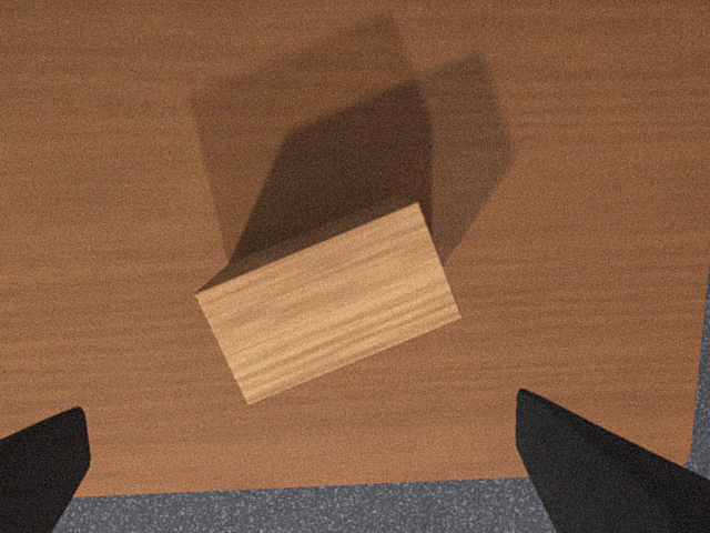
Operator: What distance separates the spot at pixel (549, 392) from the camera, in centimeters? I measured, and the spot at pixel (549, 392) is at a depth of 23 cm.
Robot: 23 cm
